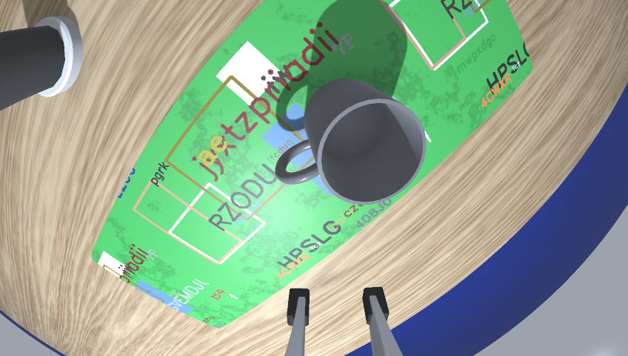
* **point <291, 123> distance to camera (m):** 0.266
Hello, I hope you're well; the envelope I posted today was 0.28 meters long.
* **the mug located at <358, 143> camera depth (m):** 0.282
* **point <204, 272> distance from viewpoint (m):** 0.353
